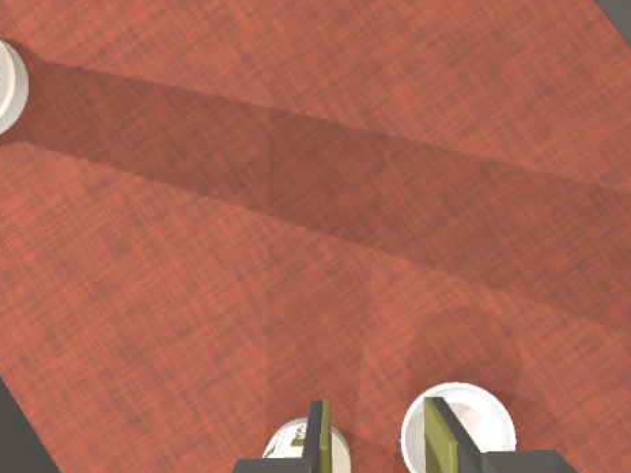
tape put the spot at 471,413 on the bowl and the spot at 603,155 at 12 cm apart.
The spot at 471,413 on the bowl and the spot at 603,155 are 12 cm apart.
